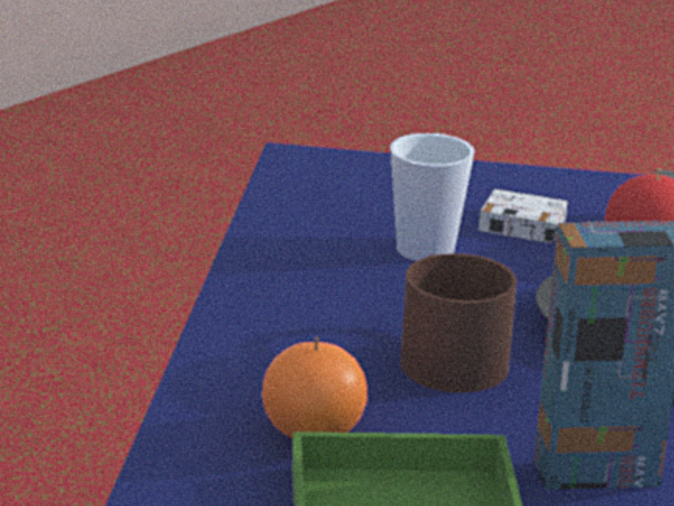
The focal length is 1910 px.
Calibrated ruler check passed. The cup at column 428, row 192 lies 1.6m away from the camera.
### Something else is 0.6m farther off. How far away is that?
2.2m

